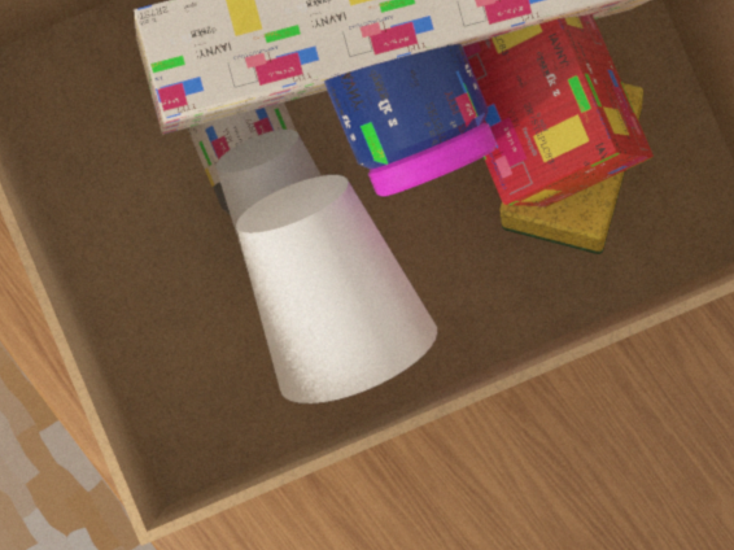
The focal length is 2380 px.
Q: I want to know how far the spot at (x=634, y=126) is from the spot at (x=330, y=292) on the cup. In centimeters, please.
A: roughly 19.5cm
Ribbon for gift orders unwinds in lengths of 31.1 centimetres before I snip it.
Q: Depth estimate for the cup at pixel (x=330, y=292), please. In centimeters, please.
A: Roughly 122.3cm from the viewpoint.
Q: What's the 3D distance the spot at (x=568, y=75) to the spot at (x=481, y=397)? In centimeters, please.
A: I get 17.6cm.
